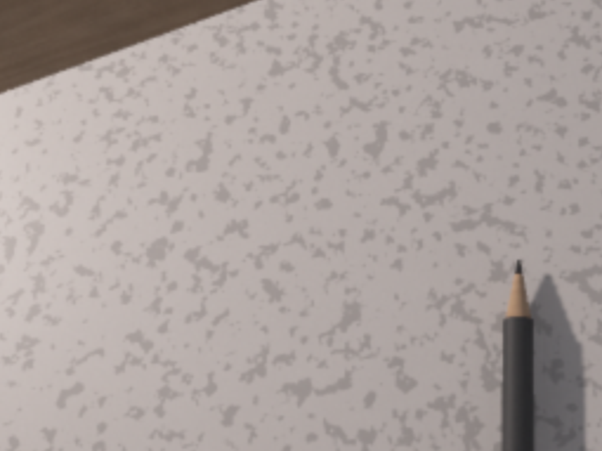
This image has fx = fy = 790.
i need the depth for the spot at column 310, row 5 24.7 cm
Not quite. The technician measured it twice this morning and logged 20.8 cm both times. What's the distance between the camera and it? 20.8 cm
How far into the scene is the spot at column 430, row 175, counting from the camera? 17.7 cm
